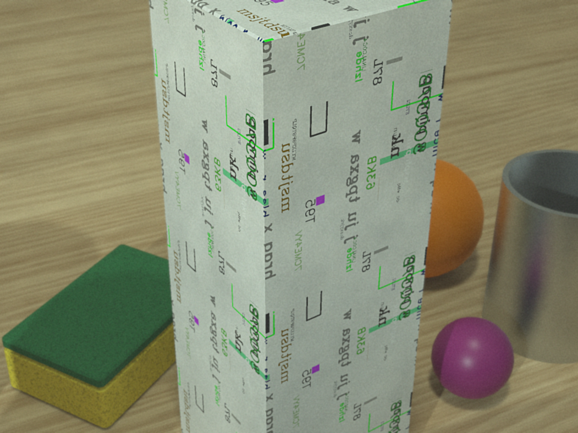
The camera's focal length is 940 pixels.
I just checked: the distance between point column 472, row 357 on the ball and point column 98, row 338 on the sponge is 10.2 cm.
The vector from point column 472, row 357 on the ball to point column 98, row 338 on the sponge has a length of 10.2 cm.
